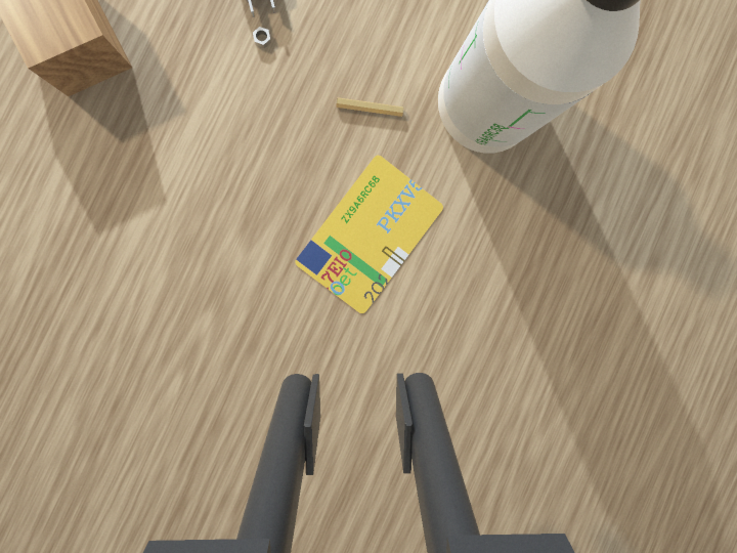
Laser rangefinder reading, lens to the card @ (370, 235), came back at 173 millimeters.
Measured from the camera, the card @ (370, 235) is 173 millimeters away.
